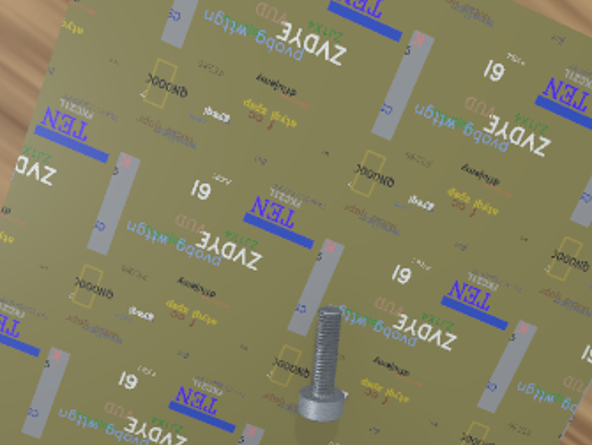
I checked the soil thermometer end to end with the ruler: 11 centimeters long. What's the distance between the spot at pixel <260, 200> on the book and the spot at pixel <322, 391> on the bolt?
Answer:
Approx. 5 centimeters.
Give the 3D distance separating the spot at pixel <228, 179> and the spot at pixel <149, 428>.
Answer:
Approx. 6.9 centimeters.
